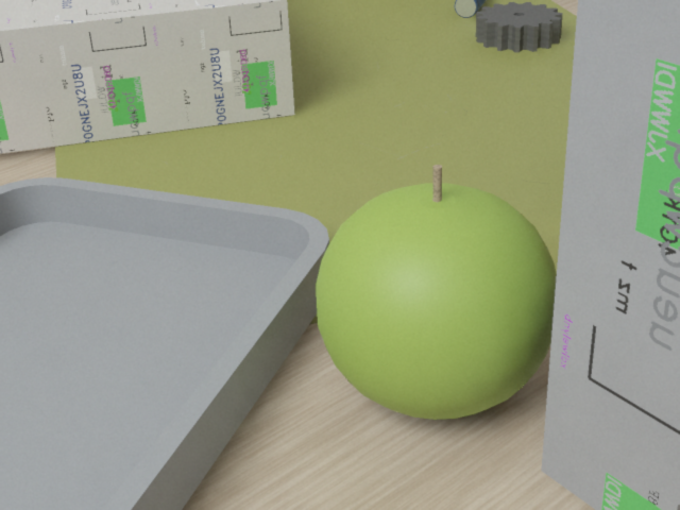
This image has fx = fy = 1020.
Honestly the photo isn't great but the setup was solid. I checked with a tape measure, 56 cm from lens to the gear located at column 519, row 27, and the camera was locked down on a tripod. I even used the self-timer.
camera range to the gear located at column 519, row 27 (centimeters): 56
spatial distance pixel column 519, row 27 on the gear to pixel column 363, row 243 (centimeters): 32.3
